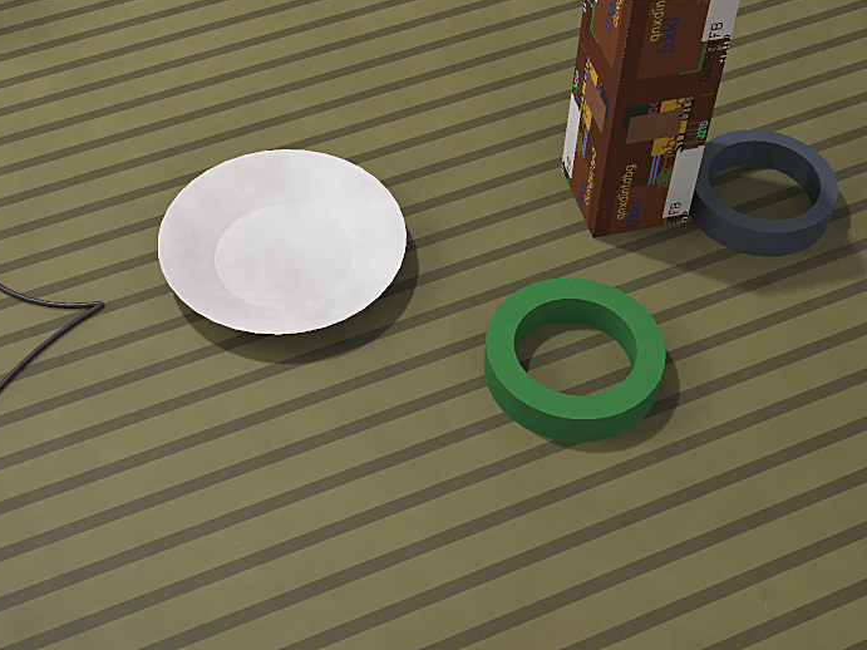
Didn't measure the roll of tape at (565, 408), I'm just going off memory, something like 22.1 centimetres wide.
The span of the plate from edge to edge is 16.4 centimetres.
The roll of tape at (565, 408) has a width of 10.9 centimetres.
